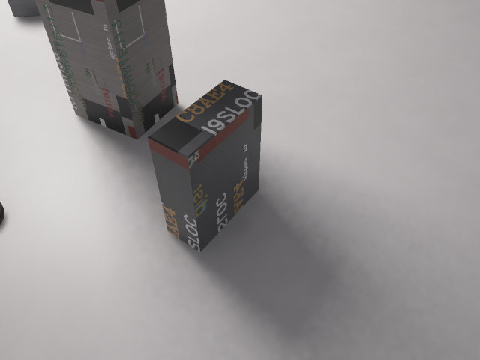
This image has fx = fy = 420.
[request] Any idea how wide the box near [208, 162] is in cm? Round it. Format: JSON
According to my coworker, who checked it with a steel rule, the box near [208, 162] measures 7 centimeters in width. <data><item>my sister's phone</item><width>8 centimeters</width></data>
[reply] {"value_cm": 7}
